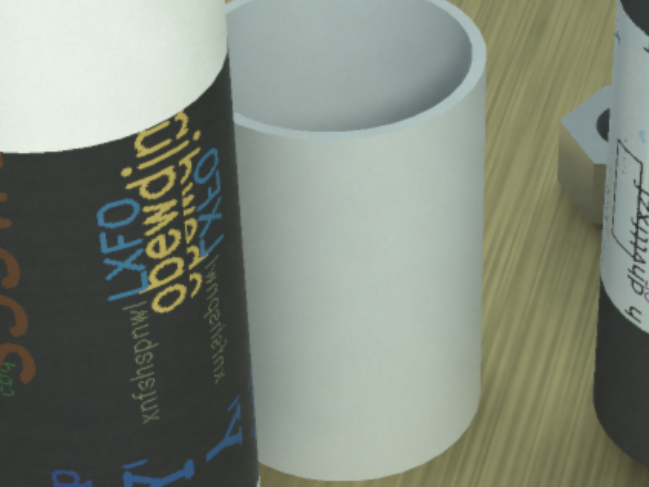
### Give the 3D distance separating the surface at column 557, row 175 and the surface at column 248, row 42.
Measured point to point, the surface at column 557, row 175 and the surface at column 248, row 42 are 133 mm apart.

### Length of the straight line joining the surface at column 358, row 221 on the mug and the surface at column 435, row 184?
Between the surface at column 358, row 221 on the mug and the surface at column 435, row 184, the distance is 19 mm.

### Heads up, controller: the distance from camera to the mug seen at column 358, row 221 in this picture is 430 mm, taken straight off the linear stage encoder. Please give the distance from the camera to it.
In camera coordinates, the mug seen at column 358, row 221 has a depth of 430 mm.

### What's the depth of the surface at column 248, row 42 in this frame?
The camera depth at the surface at column 248, row 42 is 468 mm.

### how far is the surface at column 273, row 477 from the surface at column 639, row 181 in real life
Between the surface at column 639, row 181 and the surface at column 273, row 477, the distance is 112 mm.

